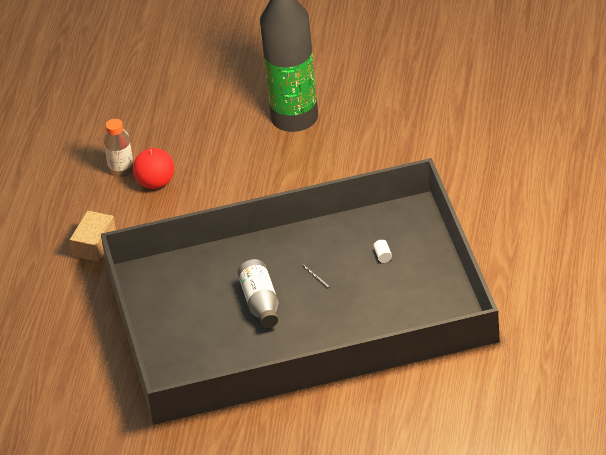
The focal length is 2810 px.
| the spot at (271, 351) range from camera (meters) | 4.8 |
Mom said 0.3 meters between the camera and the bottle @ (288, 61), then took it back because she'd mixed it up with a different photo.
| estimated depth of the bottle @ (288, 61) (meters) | 5 |
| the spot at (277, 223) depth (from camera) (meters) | 5 |
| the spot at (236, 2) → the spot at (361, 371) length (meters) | 1 |
